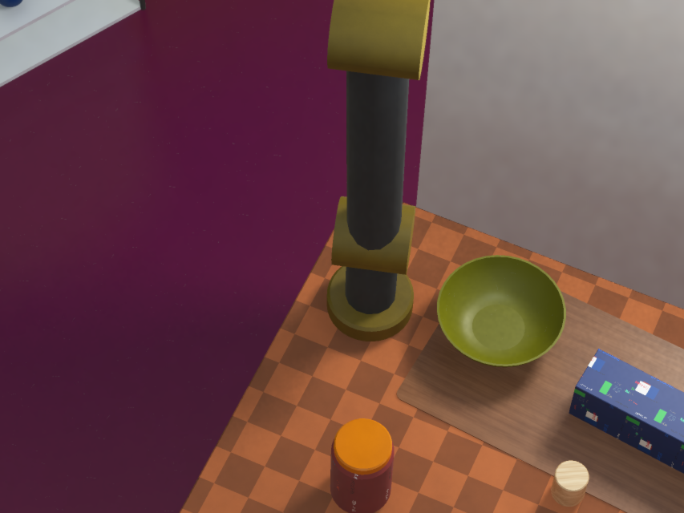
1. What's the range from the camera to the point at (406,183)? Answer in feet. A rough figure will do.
13 feet.
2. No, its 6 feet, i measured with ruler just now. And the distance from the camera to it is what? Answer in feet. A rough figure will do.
6 feet.
